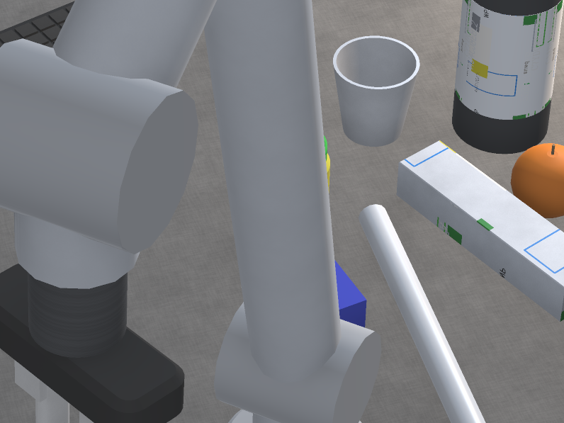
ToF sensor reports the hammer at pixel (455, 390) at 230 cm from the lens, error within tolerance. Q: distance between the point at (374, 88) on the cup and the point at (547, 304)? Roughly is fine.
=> roughly 33 cm
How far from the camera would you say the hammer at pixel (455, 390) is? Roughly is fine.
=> 230 cm
